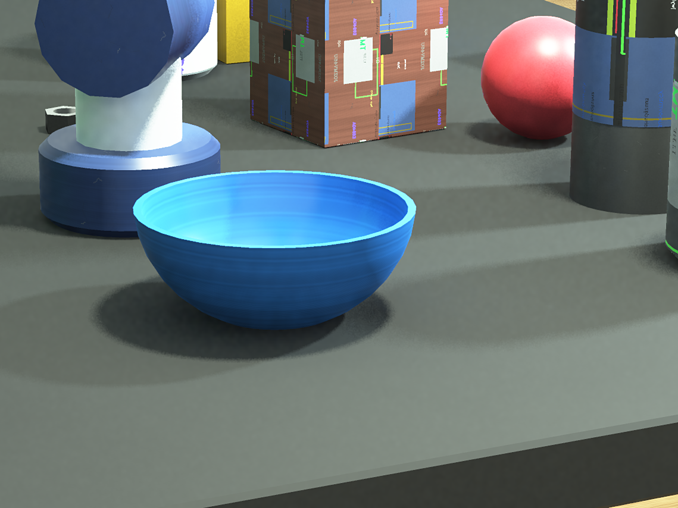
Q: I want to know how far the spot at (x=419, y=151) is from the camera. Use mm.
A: 1146
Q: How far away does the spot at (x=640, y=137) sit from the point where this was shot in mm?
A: 1032
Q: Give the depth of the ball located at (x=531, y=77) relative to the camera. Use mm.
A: 1136
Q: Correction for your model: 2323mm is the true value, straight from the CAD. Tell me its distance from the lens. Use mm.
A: 2323
